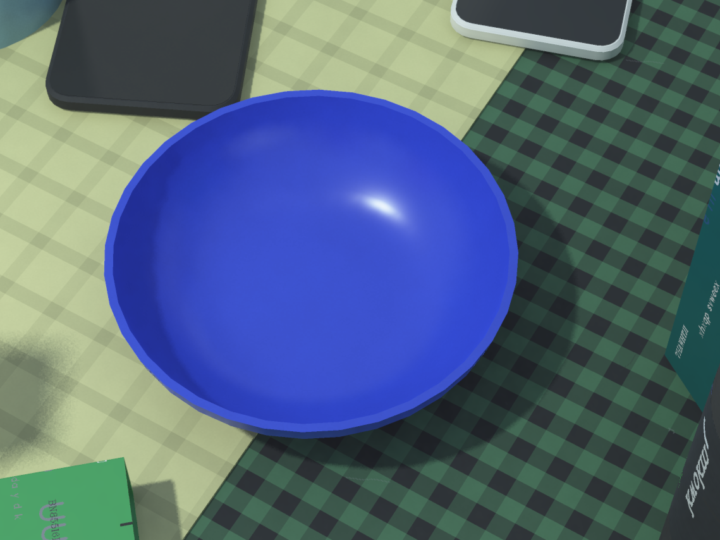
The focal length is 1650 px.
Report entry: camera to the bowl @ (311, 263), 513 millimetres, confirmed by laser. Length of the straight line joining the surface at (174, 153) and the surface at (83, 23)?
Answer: 85 millimetres
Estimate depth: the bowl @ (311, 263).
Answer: 513 millimetres
